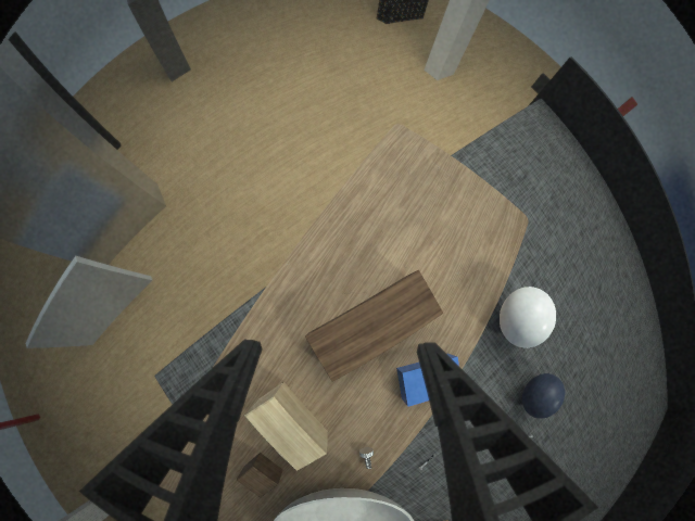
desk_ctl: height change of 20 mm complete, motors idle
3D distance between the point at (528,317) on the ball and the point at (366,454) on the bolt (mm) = 210
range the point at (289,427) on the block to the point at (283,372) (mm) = 63
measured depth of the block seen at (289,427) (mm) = 177
